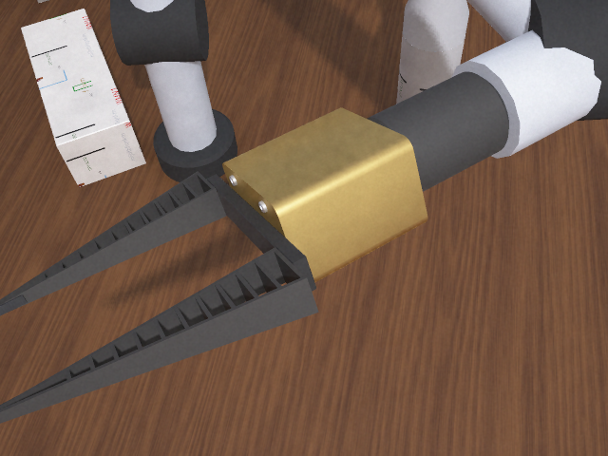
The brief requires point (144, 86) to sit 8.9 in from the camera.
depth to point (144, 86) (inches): 30.6
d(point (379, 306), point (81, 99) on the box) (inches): 14.6
